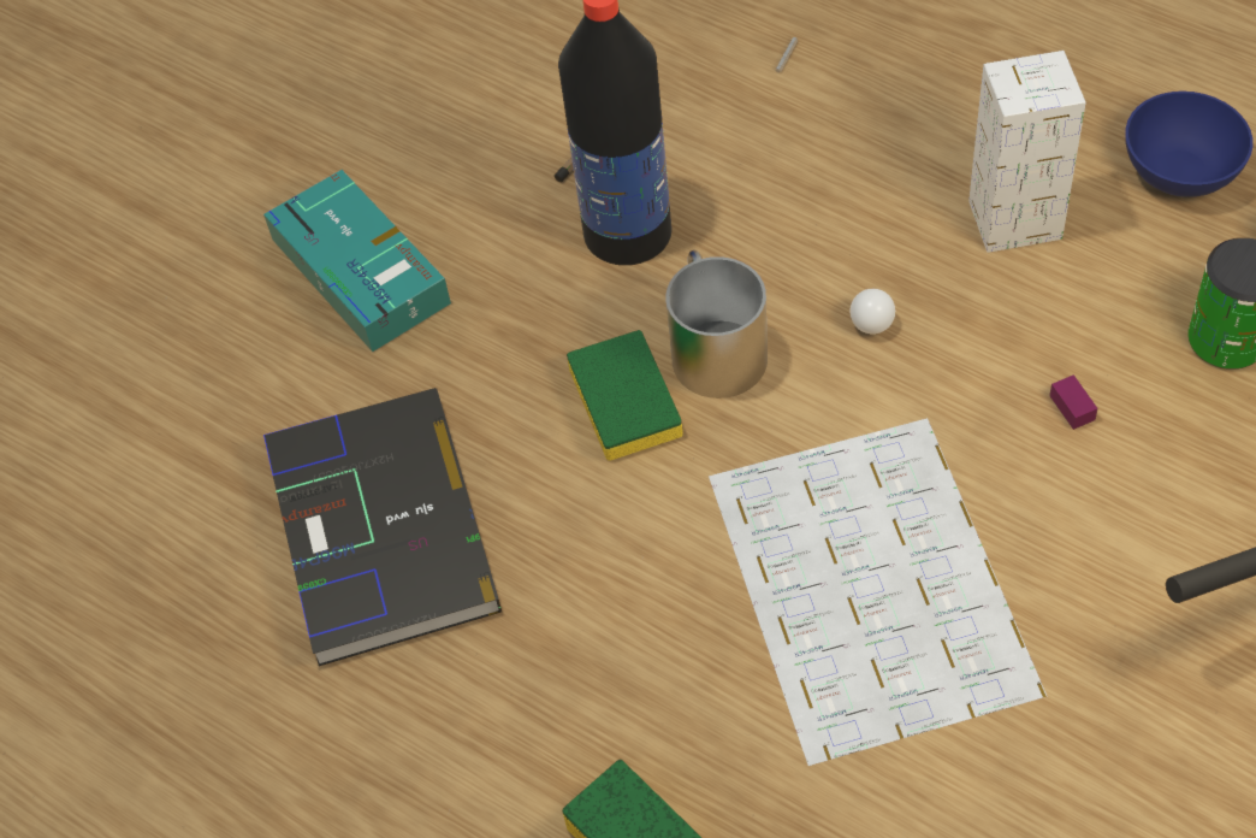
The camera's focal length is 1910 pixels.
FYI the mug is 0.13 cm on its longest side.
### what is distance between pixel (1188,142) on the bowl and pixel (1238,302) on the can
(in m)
About 0.3 m

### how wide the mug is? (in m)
About 0.09 m

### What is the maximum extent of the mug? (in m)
About 0.13 m, going by the photo. Is 0.13 cm a typo?

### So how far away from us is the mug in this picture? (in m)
About 1.81 m

